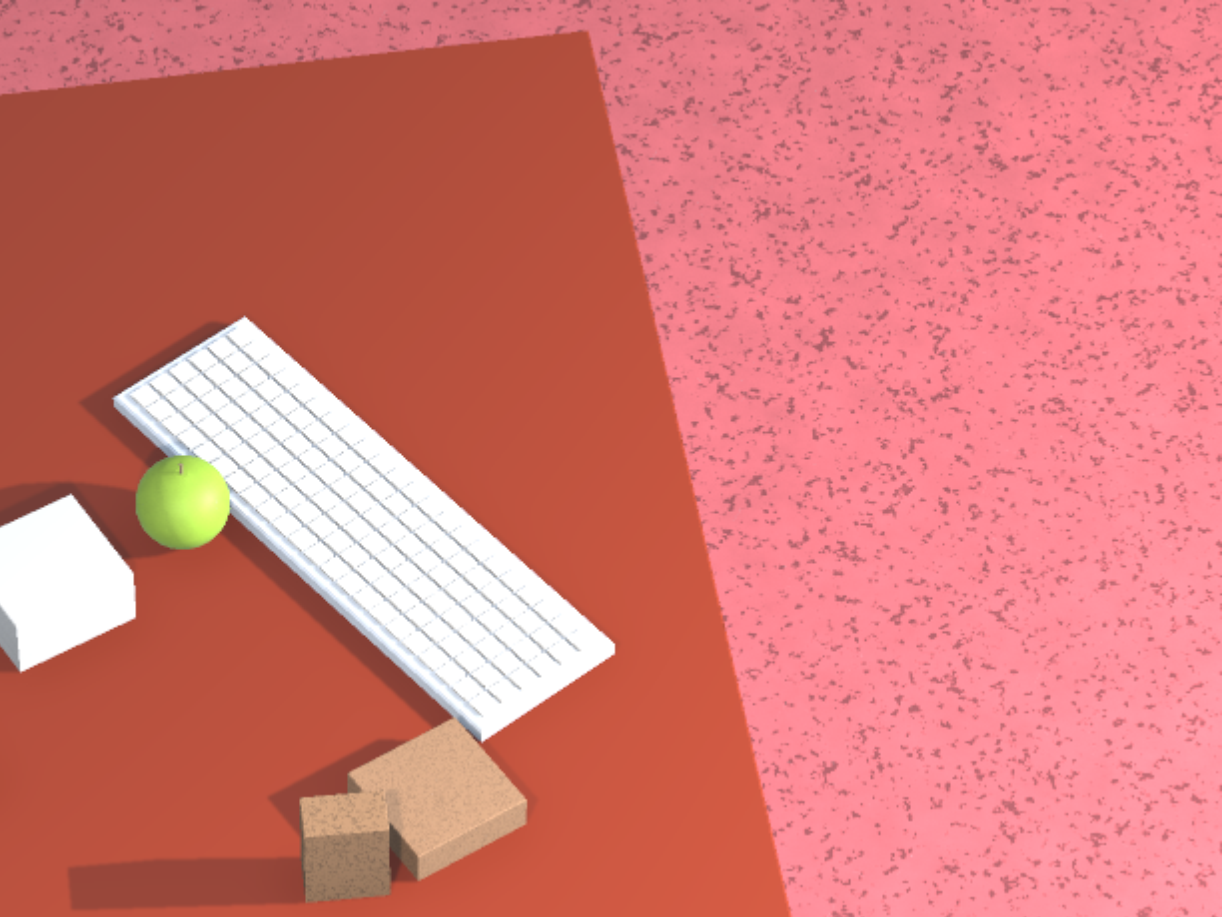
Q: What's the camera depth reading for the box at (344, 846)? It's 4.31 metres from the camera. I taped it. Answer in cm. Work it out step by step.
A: Depth ~ 431.0 cm, as given
So the depth is 431.0 cm.
